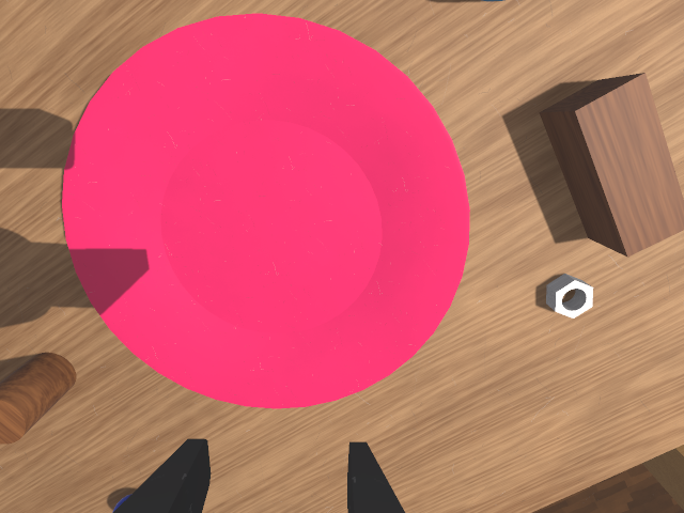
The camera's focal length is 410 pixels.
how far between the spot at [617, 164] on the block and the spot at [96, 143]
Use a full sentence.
Going straight from the spot at [617, 164] on the block to the spot at [96, 143] covers 30.2 cm.
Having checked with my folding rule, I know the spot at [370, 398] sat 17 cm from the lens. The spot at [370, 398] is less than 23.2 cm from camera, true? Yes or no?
Yes.
